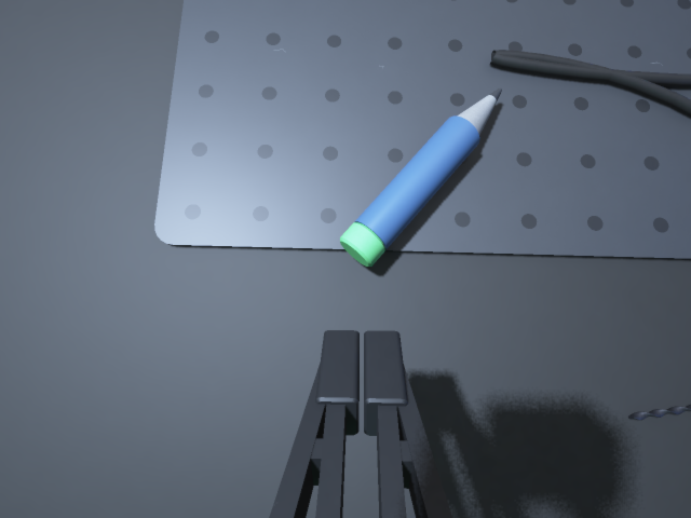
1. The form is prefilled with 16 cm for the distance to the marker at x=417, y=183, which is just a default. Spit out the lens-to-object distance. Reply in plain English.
That's 14.5 cm.
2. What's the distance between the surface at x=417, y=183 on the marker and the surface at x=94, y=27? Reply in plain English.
Straight line: 17.1 cm.
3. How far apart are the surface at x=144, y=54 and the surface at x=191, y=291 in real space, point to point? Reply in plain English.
About 11.6 cm, straight-line.
